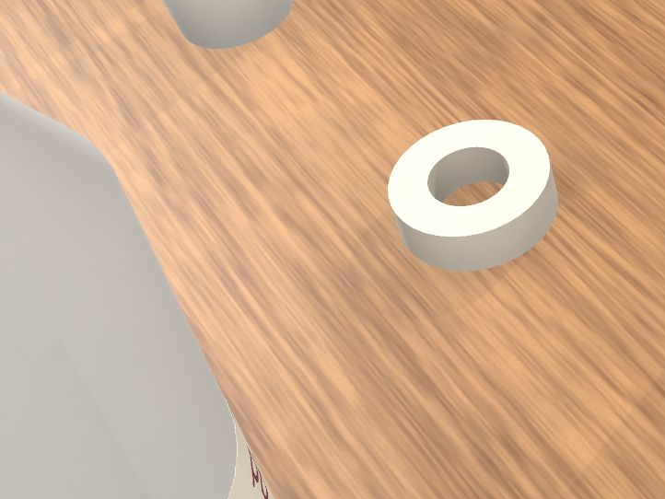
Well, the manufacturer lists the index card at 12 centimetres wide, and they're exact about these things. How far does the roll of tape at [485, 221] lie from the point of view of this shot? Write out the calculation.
True size ≈ 6.2 cm
Edges: (395, 219), (551, 171)
Apparent size = √((551 - 395)² + (219 - 171)²) = 163 px
Focal length ≈ 1650 px
Distance = focal length · true size / apparent size = 1650 · 6.2 / 163 = 62.8 cm
